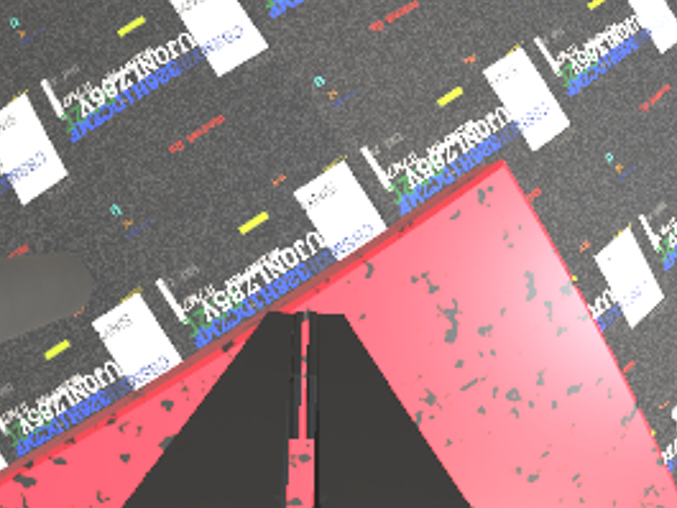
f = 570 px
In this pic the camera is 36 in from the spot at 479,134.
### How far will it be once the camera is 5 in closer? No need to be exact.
That would be 31 in.

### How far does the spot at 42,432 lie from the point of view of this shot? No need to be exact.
The depth is 33 in.

